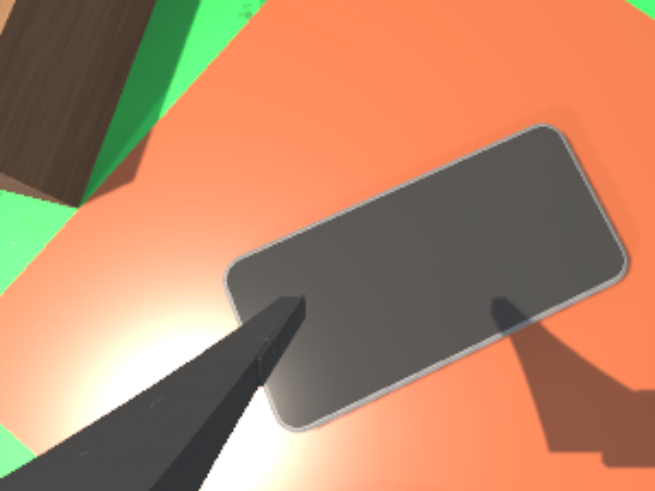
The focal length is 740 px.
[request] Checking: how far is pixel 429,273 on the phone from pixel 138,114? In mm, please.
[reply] 144
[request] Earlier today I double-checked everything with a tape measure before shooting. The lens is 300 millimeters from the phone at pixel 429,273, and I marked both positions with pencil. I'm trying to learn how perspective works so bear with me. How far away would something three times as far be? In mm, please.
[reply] 900
